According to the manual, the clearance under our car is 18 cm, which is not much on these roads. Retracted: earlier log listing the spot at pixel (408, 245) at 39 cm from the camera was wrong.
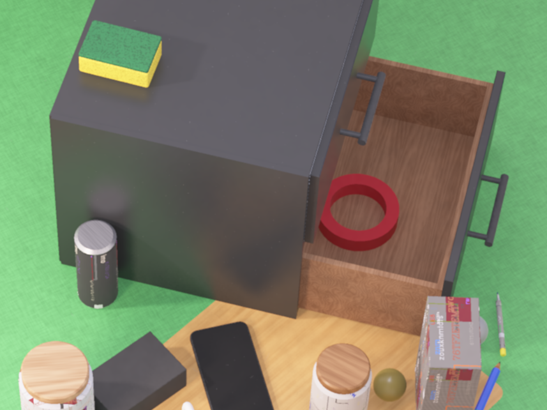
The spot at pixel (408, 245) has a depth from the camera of 298 cm.
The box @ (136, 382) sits 281 cm from the camera.
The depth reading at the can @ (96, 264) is 283 cm.
